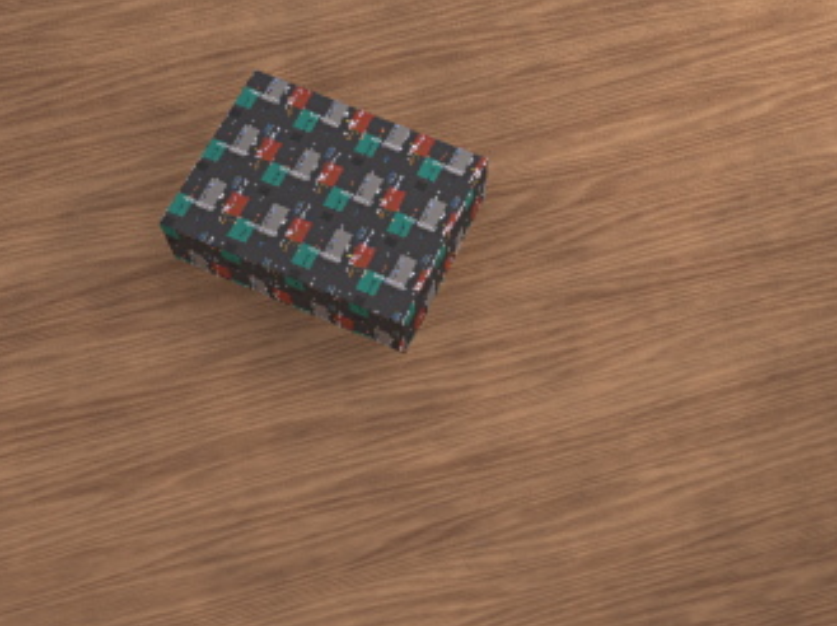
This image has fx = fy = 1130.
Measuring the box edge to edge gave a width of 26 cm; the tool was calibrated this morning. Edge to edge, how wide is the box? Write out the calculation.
Actual size ≈ 26.0 cm (from the question)
Answer: 26.0 cm
